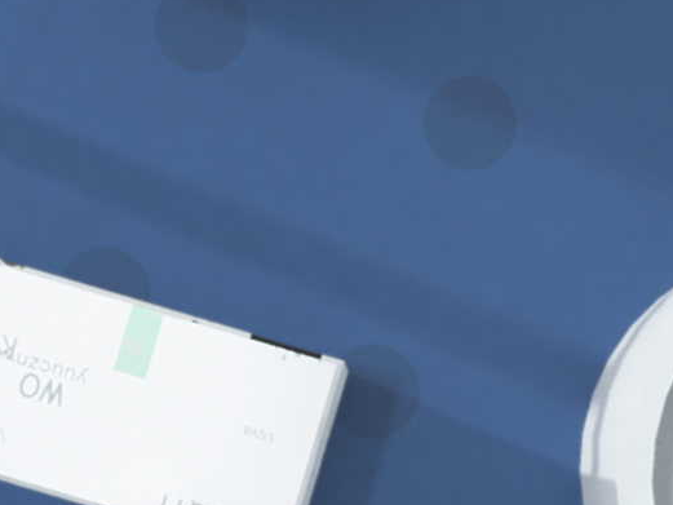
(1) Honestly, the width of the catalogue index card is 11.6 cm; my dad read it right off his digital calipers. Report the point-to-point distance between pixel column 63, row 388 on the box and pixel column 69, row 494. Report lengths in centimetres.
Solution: About 1.4 cm
